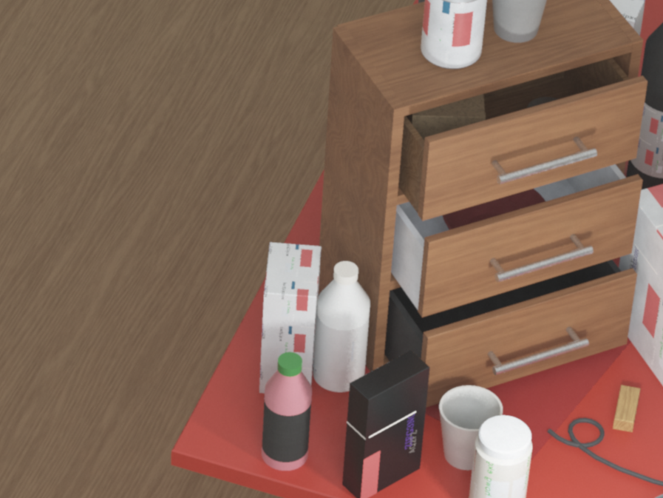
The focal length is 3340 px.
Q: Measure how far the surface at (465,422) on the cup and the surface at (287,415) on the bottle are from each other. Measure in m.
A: 0.25
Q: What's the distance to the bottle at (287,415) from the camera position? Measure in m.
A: 4.1
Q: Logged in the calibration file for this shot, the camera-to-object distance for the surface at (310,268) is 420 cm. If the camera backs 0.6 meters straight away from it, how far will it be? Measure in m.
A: 4.8
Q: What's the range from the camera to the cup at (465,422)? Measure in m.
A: 4.23
